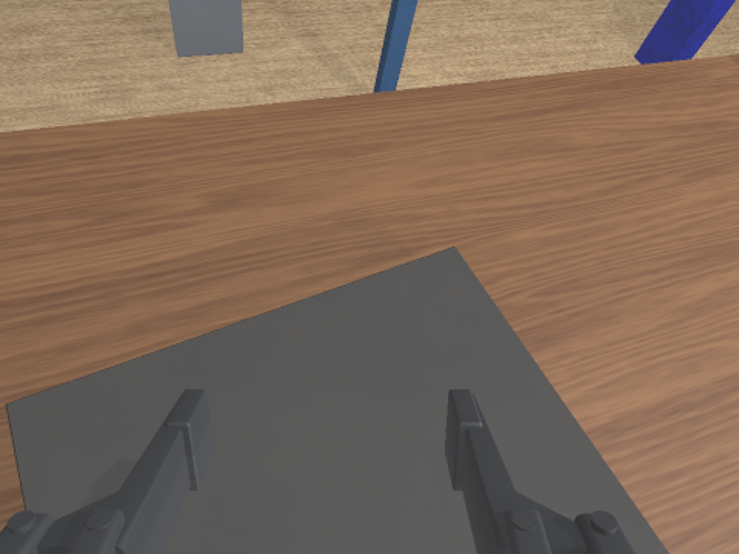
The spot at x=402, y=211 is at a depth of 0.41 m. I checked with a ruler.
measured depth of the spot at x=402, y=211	0.41 m
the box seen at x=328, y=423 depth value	0.269 m
